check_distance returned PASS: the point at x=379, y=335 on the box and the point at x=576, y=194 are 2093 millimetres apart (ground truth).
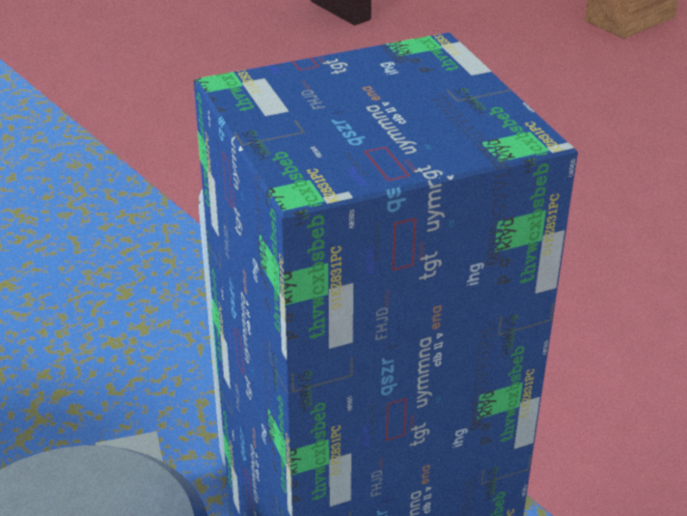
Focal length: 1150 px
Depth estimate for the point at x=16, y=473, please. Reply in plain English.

338 millimetres from the camera.

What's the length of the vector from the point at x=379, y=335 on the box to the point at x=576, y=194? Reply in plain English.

Based on your figure, 2093 millimetres.

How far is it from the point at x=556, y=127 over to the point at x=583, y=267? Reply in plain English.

508 millimetres

